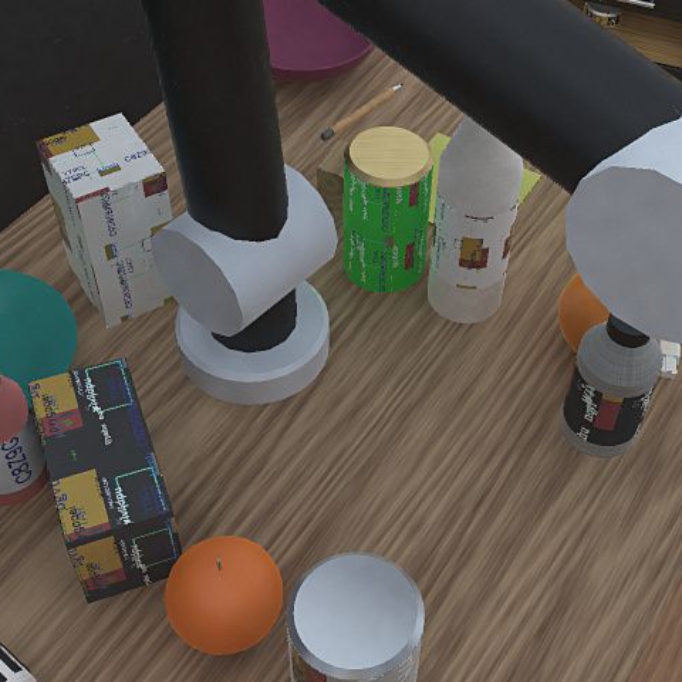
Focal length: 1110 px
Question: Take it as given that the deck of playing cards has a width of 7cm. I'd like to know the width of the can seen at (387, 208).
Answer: 6.3cm

